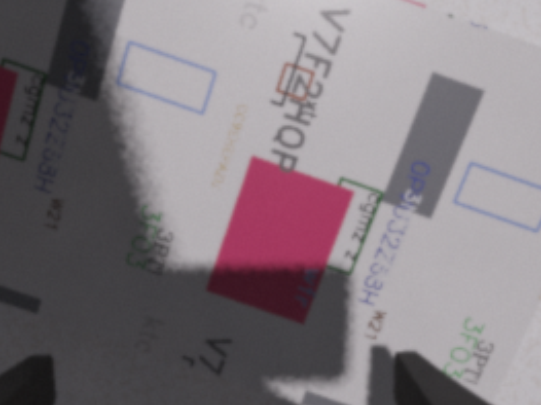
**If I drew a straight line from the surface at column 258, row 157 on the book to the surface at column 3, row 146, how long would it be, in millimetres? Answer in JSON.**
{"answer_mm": 79}

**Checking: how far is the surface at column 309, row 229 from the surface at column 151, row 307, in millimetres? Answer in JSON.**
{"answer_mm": 57}

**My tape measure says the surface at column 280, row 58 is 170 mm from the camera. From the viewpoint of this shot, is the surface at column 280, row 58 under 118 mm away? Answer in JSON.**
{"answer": false}

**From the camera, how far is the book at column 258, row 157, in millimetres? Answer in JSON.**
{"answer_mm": 175}

